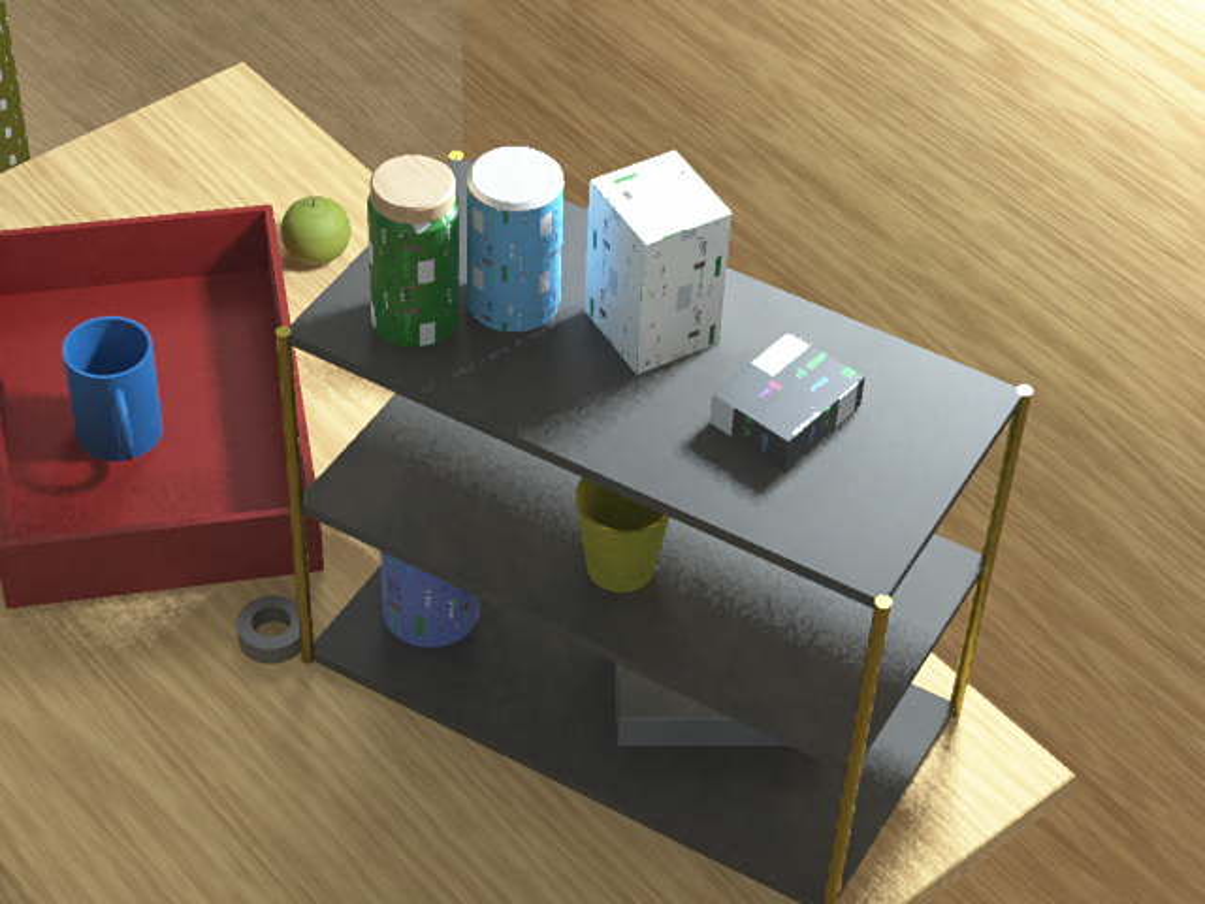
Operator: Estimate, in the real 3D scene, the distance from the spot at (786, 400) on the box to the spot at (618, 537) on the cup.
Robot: 0.6 ft
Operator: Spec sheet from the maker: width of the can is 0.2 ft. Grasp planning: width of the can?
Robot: 0.2 ft
